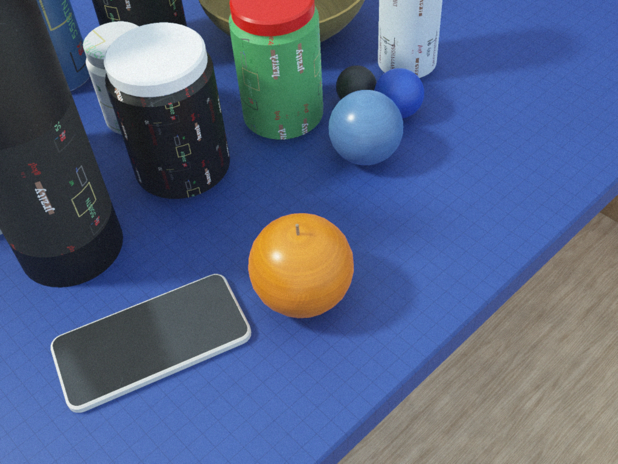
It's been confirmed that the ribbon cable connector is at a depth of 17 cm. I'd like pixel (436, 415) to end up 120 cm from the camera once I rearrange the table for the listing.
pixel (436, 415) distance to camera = 149.5 cm
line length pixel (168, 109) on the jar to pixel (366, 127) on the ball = 16.7 cm
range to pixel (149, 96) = 58.8 cm
